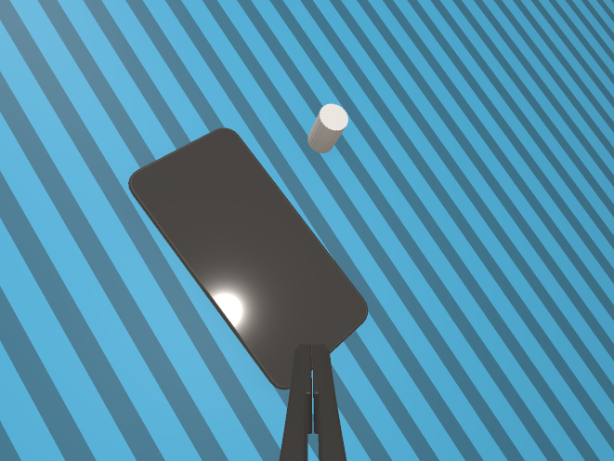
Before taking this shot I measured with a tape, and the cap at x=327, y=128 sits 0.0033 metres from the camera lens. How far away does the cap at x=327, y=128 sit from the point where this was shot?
I think there's been a mix-up: it looks like 0.219 metres, not 0.0033 metres.
